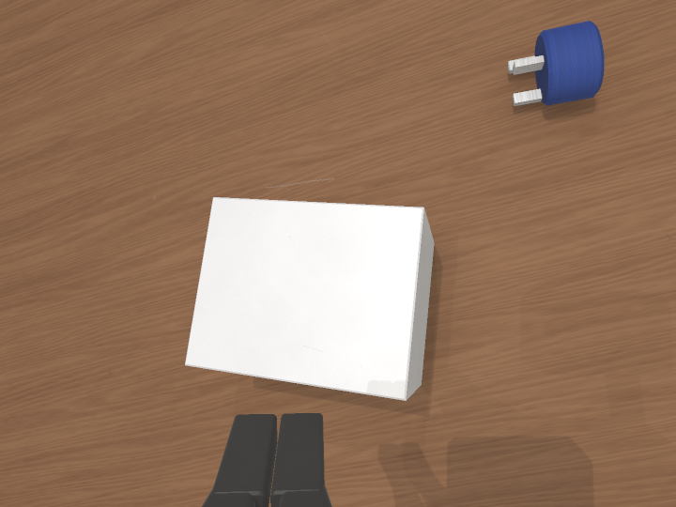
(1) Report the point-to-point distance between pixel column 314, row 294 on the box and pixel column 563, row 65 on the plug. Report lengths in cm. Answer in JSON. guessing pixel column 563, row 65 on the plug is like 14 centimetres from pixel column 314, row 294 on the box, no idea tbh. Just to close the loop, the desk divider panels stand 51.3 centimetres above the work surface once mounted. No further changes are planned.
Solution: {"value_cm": 18.3}
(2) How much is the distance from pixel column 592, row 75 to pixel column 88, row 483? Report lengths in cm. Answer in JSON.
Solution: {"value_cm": 40.3}
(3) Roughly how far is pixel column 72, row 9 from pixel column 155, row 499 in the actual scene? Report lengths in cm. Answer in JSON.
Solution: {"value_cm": 40}
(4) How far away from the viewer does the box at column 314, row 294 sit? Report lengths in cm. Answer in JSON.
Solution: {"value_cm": 21.8}
